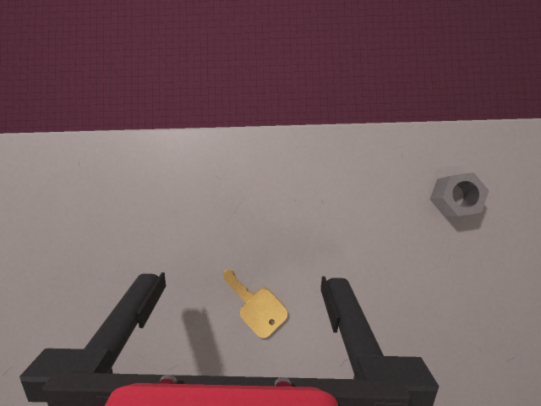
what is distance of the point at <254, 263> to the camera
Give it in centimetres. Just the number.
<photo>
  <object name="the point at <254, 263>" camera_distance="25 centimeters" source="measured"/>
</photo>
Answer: 25
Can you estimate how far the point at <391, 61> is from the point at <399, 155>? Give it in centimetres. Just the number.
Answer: 113.7
